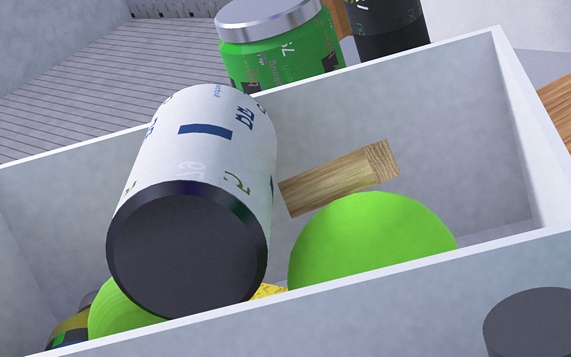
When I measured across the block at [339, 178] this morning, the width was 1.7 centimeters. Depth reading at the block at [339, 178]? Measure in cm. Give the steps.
Real span ≈ 1.7 cm (from the question)
Edges: (331, 160), (346, 195)
Apparent span = √((346 - 331)² + (195 - 160)²) = 38 px
Focal length ≈ 970 px
Depth = focal length · real span / apparent span = 970 · 1.7 / 38 = 43.4 cm
